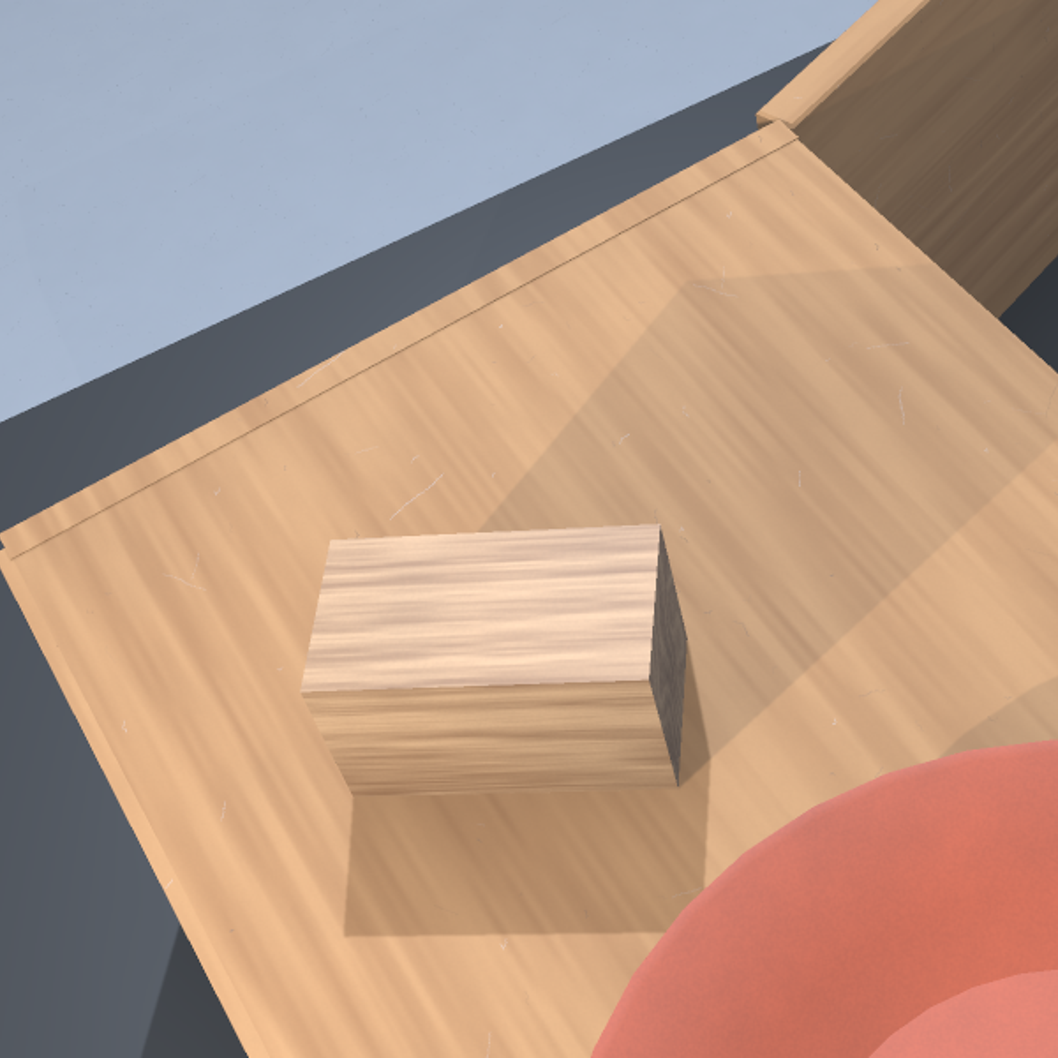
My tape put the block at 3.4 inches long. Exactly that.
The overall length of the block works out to 3.4 inches.
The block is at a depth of 17.2 inches.
